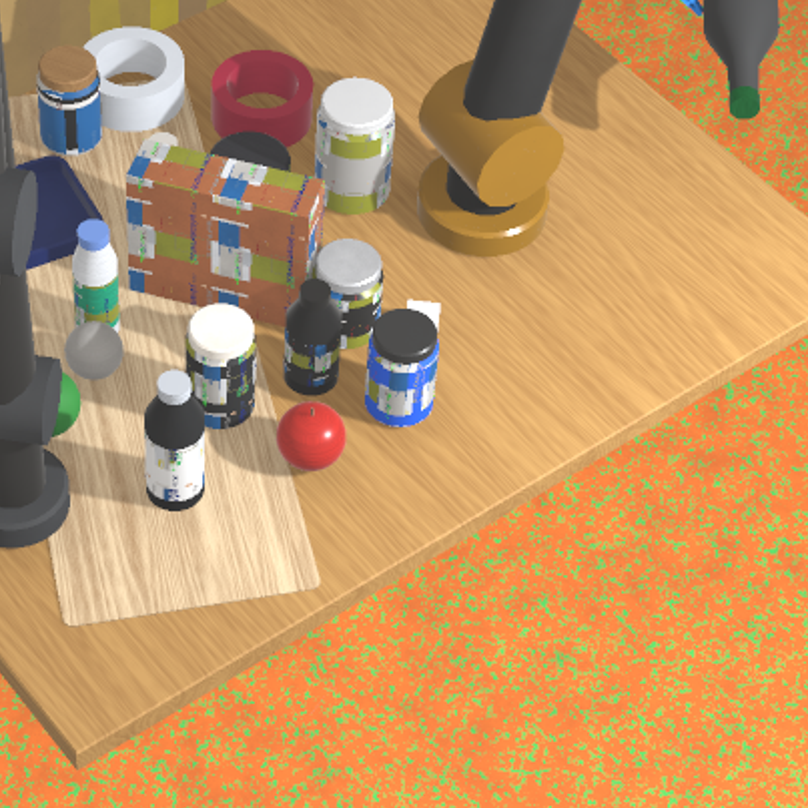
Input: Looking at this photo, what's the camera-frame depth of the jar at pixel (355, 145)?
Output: I'd say 8.2 ft.
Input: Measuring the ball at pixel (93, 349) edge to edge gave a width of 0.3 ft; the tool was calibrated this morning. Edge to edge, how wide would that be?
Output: 0.3 ft
